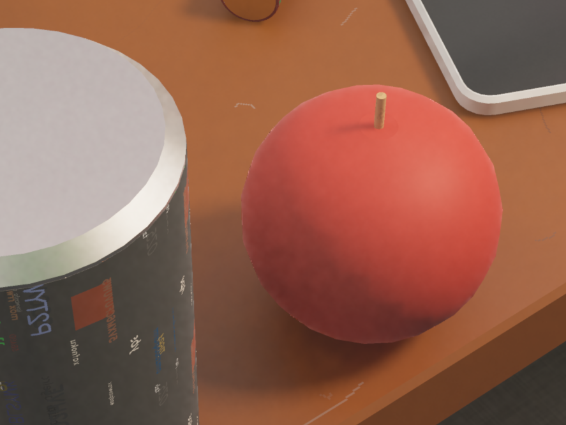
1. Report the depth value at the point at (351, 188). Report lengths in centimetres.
~35.1 centimeters
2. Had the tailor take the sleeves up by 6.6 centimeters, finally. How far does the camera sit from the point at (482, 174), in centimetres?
~36.5 centimeters
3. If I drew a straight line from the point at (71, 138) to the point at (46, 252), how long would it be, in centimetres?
~3 centimeters
